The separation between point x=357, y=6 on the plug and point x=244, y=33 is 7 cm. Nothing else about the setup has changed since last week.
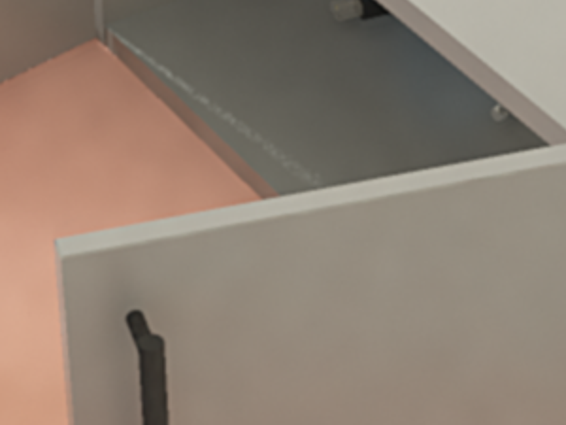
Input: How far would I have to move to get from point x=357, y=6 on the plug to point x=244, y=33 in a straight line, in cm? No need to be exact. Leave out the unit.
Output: 7
